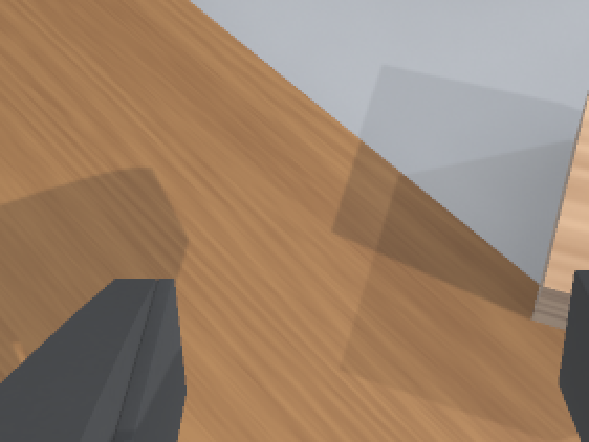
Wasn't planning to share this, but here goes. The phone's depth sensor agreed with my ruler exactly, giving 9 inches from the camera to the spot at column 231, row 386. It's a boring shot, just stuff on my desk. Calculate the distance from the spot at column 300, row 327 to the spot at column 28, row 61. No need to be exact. 5 inches
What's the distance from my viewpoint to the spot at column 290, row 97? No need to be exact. 10 inches
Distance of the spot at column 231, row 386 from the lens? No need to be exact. 9 inches
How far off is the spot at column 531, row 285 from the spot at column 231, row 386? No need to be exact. 3 inches
